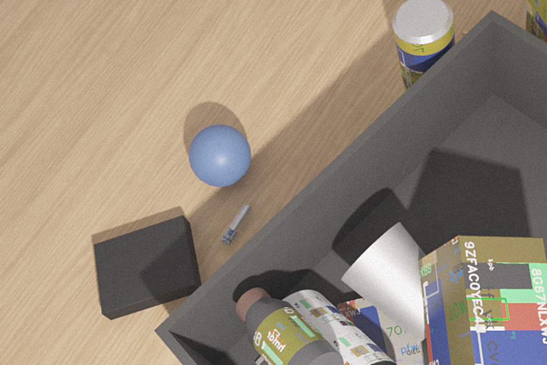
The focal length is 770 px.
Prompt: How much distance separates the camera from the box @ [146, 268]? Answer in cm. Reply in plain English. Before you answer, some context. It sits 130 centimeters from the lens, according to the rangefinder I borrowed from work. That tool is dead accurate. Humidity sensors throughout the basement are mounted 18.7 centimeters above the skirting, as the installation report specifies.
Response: The camera is 130 centimeters from the box @ [146, 268].

